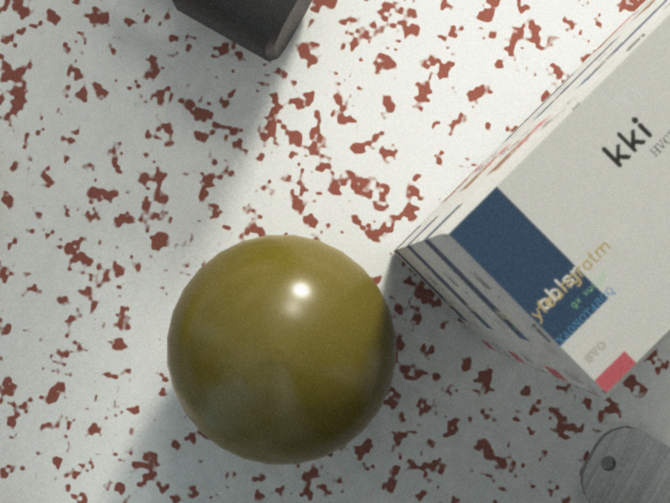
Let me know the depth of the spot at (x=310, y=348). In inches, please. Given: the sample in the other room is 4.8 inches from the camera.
13.1 inches
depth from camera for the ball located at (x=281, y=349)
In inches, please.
13 inches
